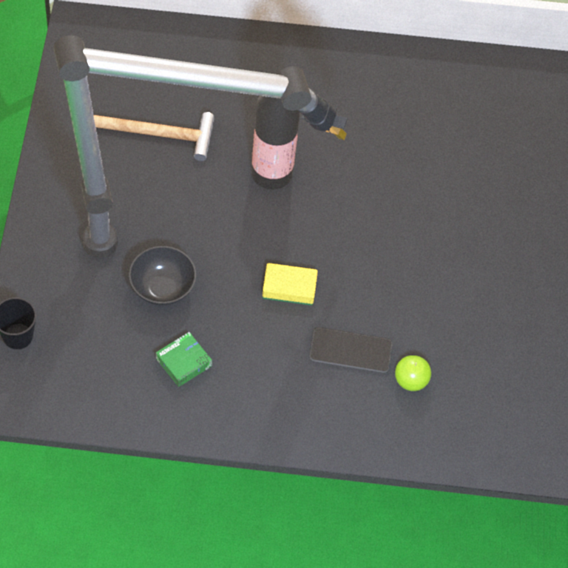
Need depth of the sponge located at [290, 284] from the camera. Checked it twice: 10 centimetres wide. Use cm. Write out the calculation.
Actual size = 10.0 cm, as given
Opposite edges: (265, 280), (314, 287)
Apparent size = sqrt((314 - 265)^2 + (287 - 280)^2) = 49 px
Focal length: about 1530 px
Depth = focal length * actual size / apparent size = 1530 * 10.0 / 49 = 312.2 cm
